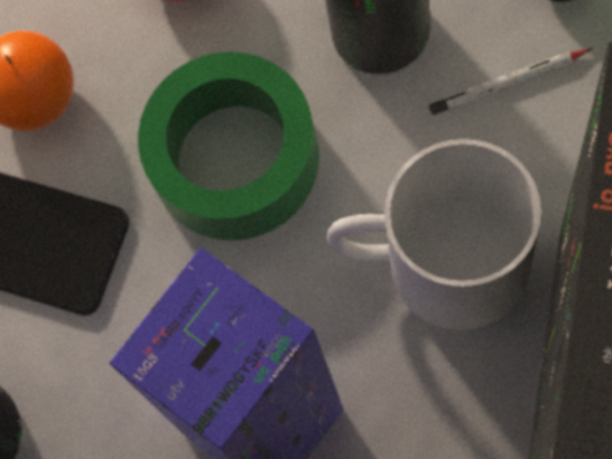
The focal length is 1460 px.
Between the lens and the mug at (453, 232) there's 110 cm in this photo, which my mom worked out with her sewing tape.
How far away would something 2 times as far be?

220 cm

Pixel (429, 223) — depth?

About 110.4 cm

